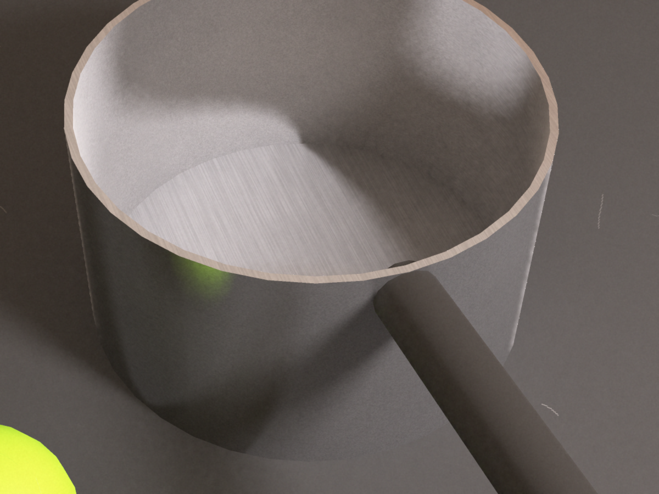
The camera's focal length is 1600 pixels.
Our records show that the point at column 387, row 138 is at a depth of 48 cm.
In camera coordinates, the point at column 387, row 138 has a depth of 48 cm.
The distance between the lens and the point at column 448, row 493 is 40.3 cm.
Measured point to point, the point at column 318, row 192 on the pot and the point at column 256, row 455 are 9.6 cm apart.
